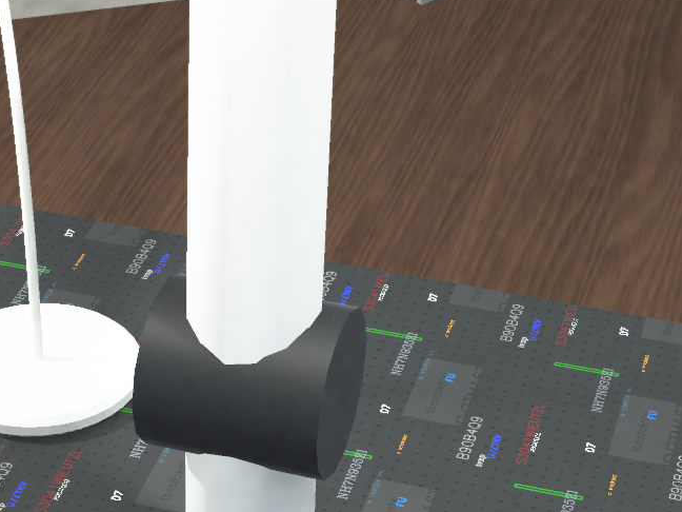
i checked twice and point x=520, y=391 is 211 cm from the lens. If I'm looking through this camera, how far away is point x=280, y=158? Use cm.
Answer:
156 cm
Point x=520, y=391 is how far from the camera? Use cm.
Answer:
211 cm
